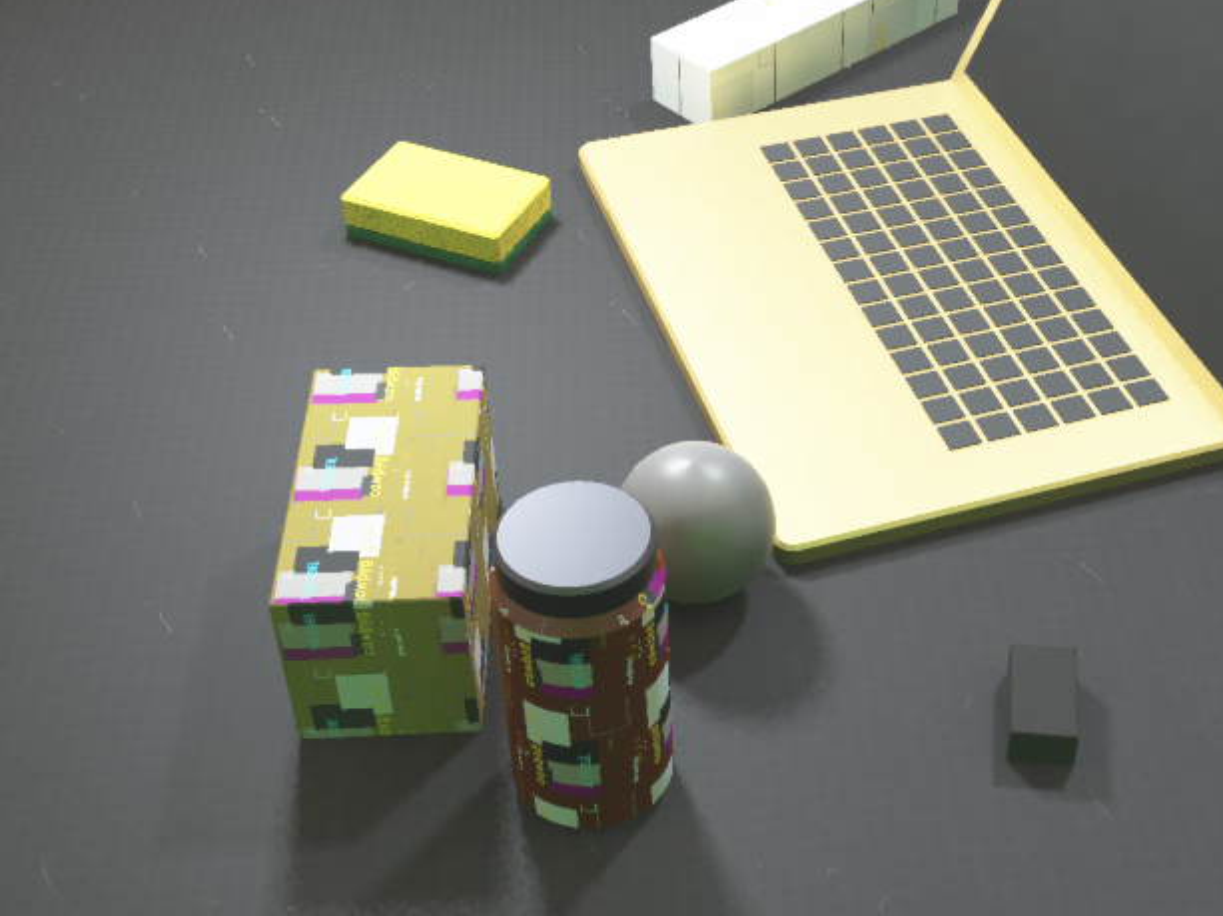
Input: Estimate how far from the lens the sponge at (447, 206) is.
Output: 97.3 cm
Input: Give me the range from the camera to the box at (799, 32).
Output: 109.1 cm
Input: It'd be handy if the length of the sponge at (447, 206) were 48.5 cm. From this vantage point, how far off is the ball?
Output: 75.9 cm
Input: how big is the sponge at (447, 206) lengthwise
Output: 9.7 cm
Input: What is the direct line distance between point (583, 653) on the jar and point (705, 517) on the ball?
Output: 12.4 cm
